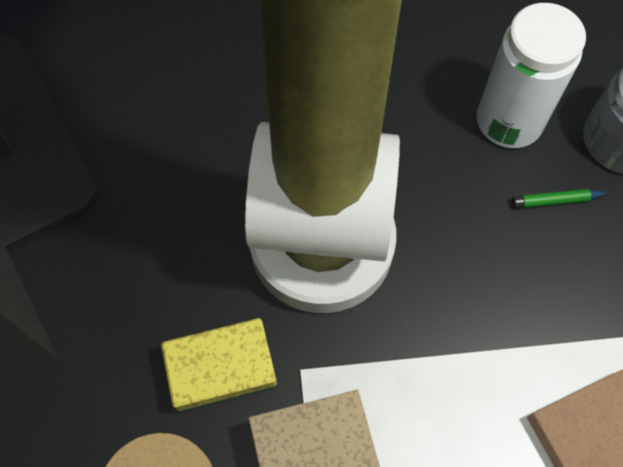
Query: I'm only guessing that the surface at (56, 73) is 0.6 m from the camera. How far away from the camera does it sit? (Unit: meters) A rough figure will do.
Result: 0.79 m
